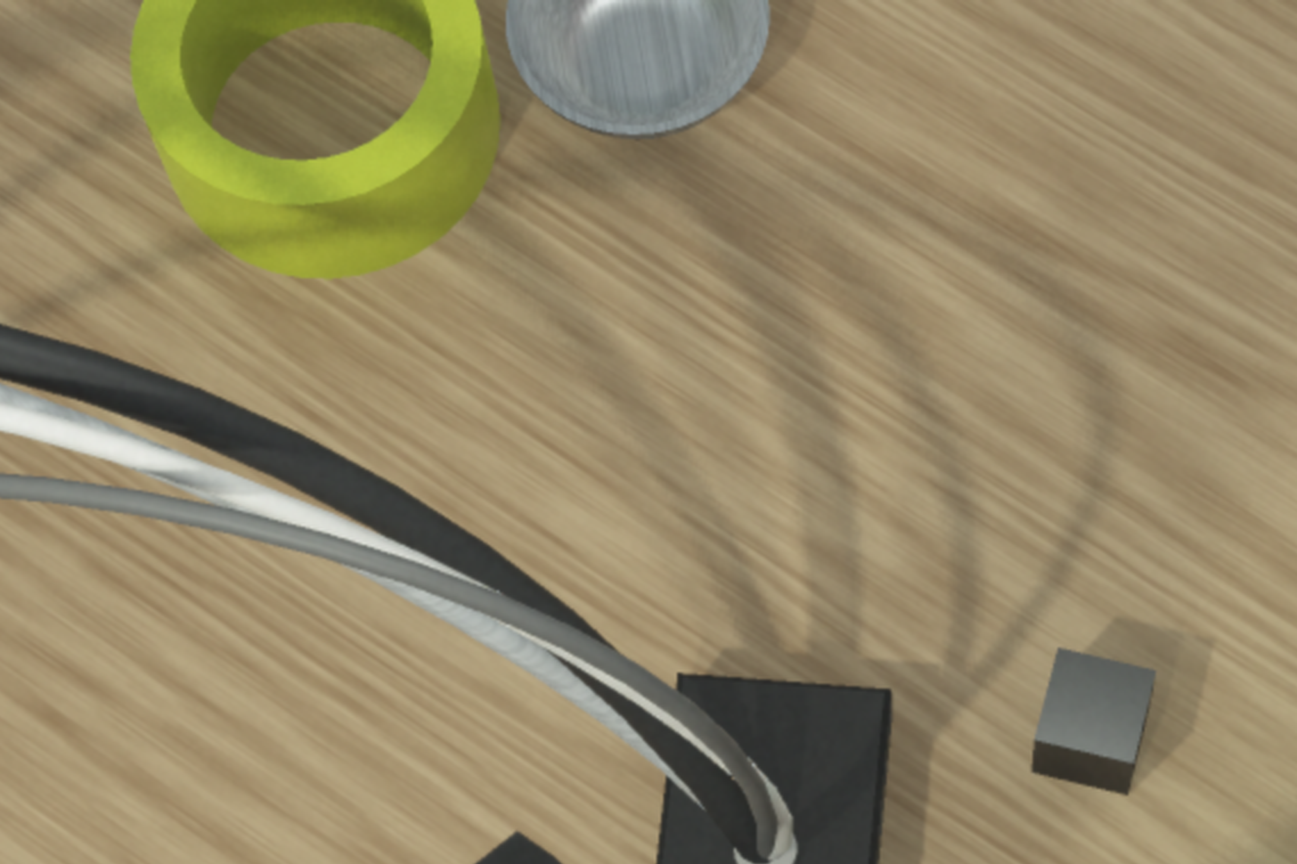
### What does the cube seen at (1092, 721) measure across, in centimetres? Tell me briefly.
Something like 3 cm.

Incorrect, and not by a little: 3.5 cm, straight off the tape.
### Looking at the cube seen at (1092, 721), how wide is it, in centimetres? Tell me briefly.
3.5 cm wide.

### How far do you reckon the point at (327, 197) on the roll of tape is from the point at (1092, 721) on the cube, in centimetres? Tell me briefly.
Straight line: 32.2 cm.

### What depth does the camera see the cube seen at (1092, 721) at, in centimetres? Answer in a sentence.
It's 116.1 cm away.

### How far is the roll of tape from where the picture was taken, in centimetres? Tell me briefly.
Depth: 120.1 cm.

